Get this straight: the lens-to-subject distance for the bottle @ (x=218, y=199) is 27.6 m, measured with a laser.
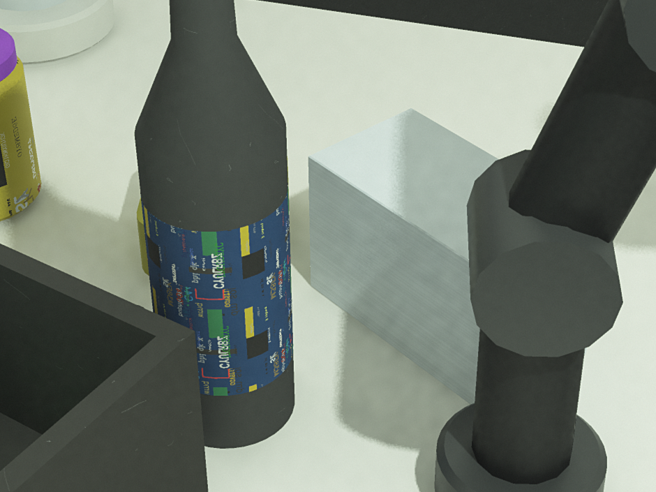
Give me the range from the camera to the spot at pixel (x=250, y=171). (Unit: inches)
about 27.5 inches

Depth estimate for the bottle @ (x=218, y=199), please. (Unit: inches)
That 27.6 m doesn't fit this picture. I'd estimate 27.6 inches.

